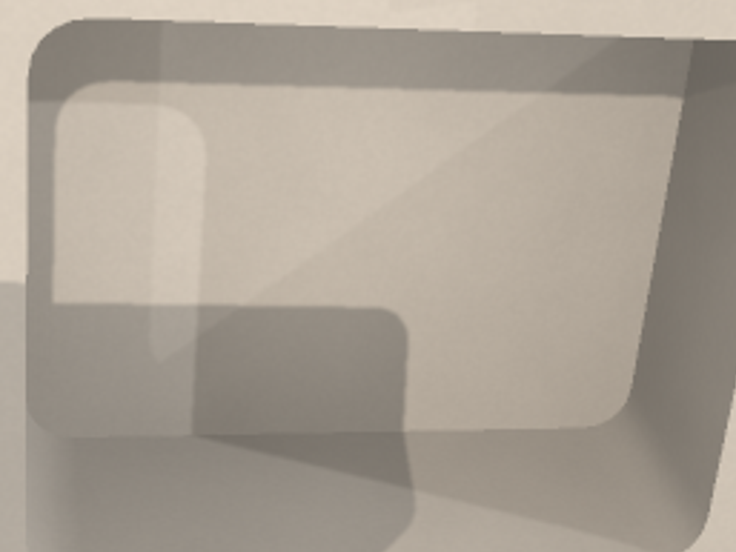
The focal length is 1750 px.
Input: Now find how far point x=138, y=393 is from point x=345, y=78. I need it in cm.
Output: About 4.8 cm
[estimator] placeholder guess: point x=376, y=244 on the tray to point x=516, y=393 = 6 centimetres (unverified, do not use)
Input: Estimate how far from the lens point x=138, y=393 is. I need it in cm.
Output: About 21.9 cm
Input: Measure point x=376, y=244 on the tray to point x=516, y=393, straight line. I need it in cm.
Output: About 3 cm
